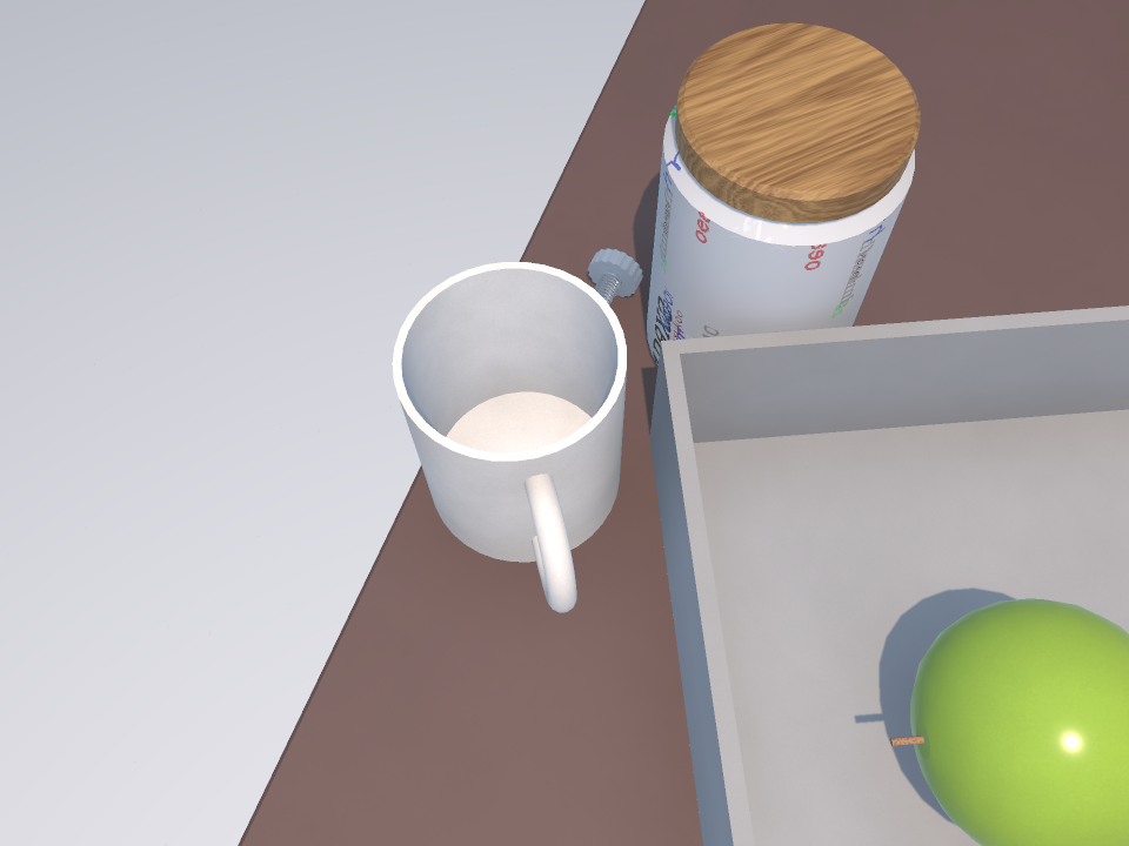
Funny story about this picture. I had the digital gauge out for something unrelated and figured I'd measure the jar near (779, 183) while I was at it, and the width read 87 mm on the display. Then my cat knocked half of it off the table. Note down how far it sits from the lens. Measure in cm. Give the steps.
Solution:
True size ≈ 8.7 cm (your figure)
Endpoints: (659, 188), (899, 210)
Apparent size = √((899 - 659)² + (210 - 188)²) = 241 px
Focal length ≈ 1010 px
Depth = focal length · true size / apparent size = 1010 · 8.7 / 241 = 36.5 cm
